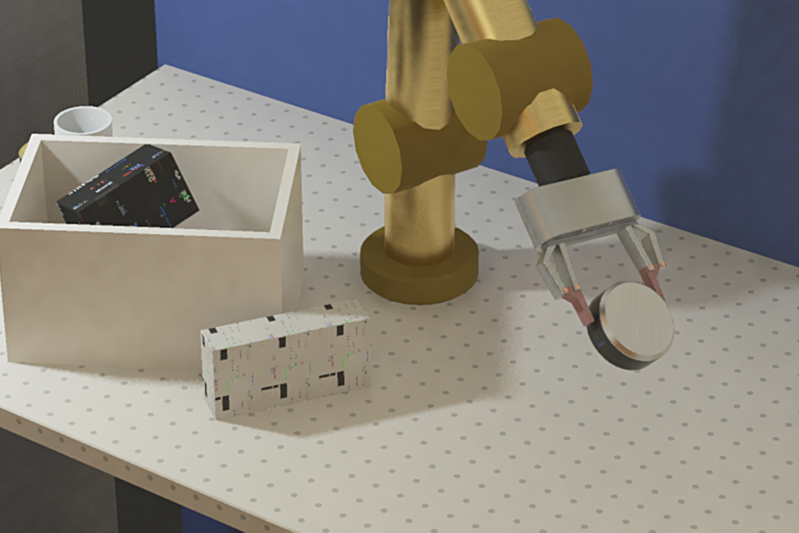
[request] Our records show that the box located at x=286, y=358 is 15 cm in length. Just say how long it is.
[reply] 15 cm
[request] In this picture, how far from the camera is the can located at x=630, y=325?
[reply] 214 cm
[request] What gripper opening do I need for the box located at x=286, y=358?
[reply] 8 cm
